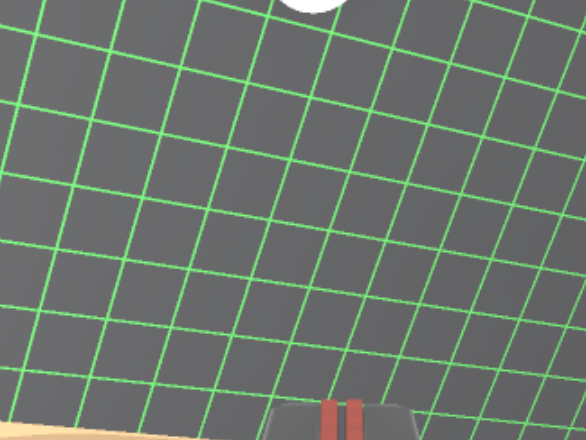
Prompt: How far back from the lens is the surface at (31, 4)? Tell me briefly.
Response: 24.8 centimetres from the camera.

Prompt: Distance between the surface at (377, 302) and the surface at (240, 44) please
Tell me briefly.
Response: Roughly 8.5 centimetres.

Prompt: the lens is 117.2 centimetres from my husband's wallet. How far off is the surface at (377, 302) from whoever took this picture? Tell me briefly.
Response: Roughly 30.9 centimetres.

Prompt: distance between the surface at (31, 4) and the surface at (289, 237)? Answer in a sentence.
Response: I get 8.9 centimetres.

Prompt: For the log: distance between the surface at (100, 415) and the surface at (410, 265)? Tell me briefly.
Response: Just about 9.1 centimetres.

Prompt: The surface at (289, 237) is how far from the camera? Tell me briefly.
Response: 29.2 centimetres from the camera.

